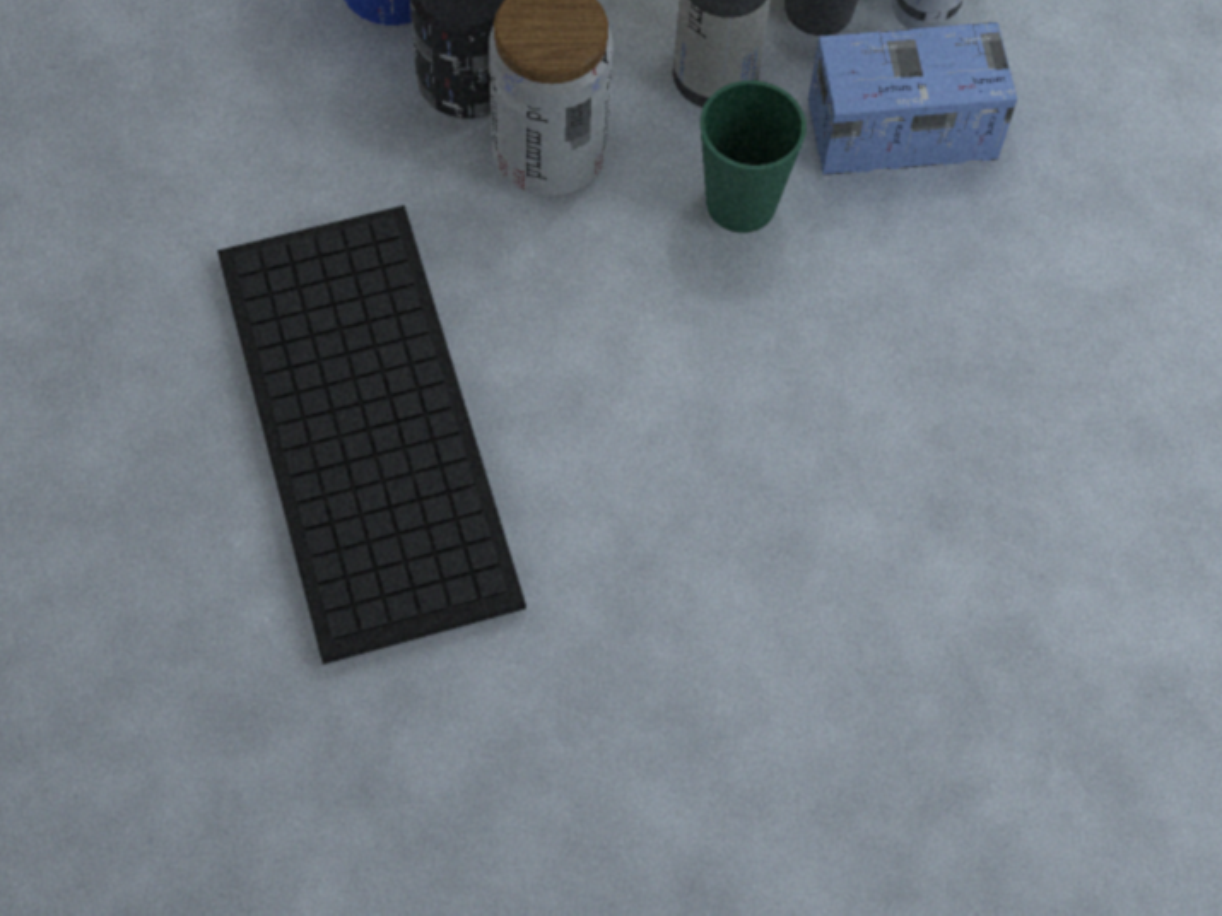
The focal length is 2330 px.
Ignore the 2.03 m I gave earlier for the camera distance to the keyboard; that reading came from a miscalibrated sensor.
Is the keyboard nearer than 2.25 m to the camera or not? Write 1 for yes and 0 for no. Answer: 1
